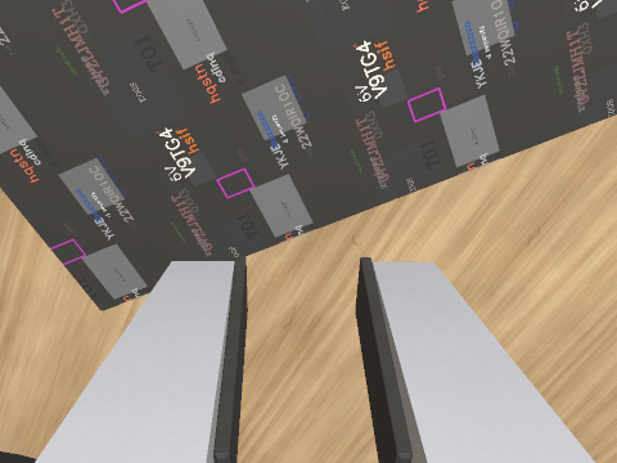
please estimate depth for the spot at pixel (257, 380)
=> 250 millimetres
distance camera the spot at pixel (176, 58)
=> 163 millimetres
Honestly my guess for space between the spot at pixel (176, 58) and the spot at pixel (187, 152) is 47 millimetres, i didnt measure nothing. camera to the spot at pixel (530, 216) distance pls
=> 214 millimetres
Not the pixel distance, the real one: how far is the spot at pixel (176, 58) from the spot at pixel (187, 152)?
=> 28 millimetres
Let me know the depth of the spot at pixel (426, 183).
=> 190 millimetres
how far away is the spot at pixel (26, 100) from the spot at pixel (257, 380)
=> 142 millimetres
